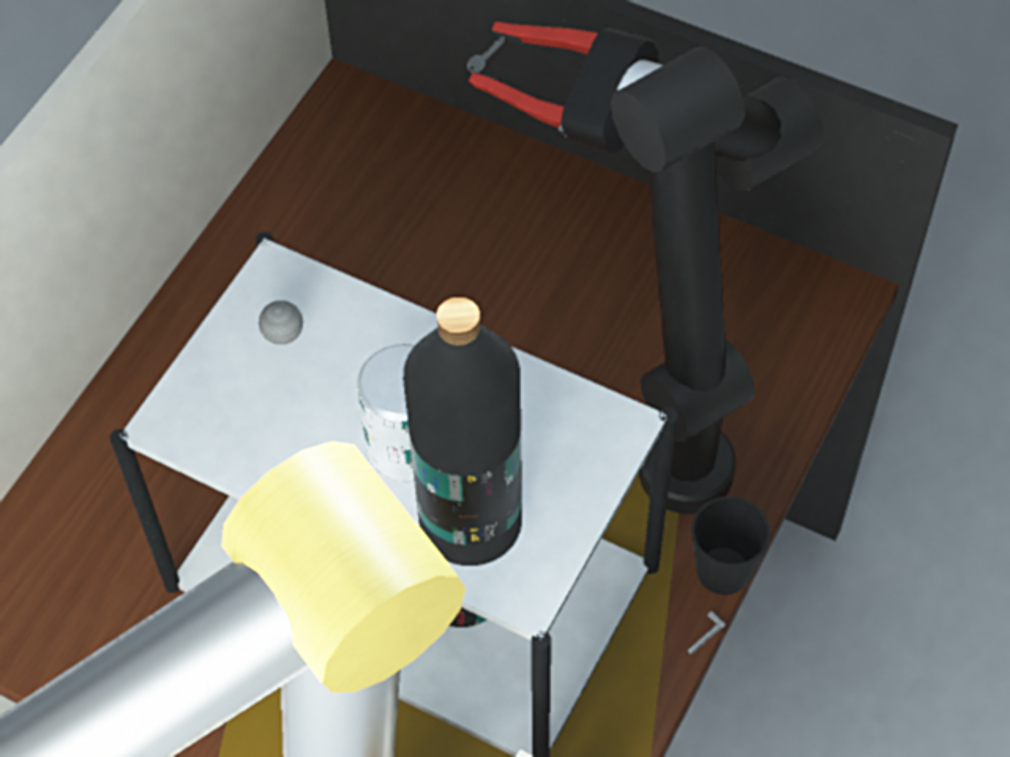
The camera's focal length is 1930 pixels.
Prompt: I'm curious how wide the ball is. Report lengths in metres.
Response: about 0.04 meters

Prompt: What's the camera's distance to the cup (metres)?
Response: about 1.94 meters

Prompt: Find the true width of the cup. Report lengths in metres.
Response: about 0.07 meters

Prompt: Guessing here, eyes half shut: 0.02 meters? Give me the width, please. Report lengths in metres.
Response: about 0.07 meters

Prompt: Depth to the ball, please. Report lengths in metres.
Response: about 1.7 meters

